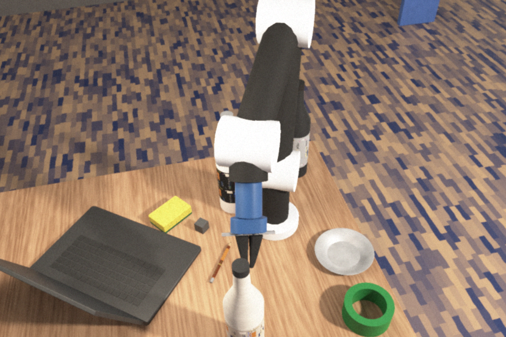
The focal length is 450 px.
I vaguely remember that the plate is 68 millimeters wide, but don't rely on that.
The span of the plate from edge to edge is 146 millimeters.
